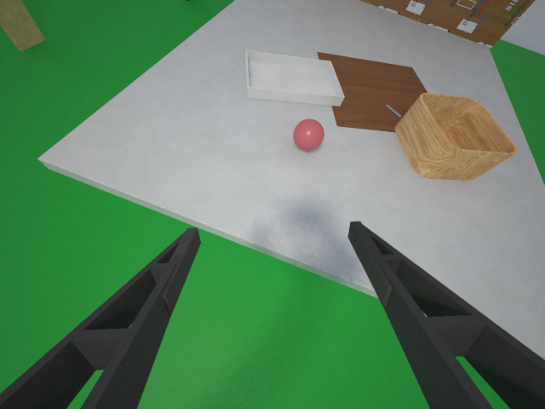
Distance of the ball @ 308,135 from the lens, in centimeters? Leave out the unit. 38.6
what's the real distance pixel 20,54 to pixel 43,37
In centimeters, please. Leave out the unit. 23.9
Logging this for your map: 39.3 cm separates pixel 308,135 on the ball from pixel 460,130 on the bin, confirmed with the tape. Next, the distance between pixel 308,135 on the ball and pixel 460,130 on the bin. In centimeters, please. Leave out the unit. 39.3
